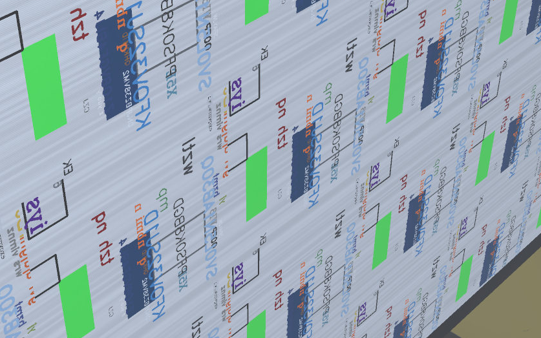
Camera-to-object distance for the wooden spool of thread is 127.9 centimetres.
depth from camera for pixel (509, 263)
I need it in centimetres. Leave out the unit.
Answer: 42.8
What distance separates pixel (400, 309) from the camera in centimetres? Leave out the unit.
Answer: 36.3
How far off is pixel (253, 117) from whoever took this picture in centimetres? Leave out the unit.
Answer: 24.7
